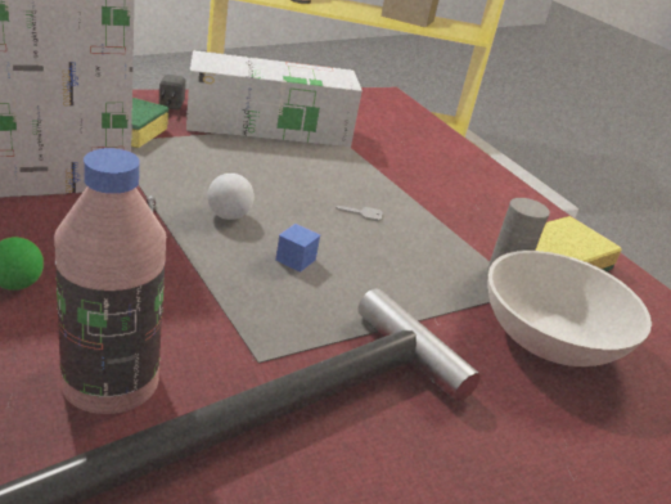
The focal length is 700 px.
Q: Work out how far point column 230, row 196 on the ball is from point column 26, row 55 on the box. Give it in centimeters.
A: Approx. 20.9 cm.
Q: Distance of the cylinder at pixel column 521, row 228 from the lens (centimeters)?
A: Approx. 63.2 cm.
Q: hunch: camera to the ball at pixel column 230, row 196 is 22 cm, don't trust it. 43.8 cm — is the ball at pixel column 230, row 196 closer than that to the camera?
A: No.
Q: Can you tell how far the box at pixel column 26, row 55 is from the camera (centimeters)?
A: Approx. 58.3 cm.
